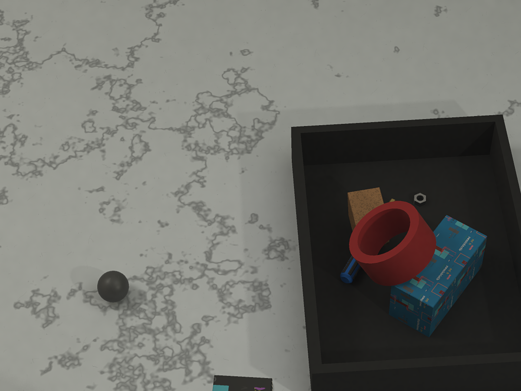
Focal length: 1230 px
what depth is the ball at 1.62 meters
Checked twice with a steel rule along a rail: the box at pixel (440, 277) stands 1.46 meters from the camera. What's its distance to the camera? 1.46 meters
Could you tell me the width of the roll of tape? 0.09 meters
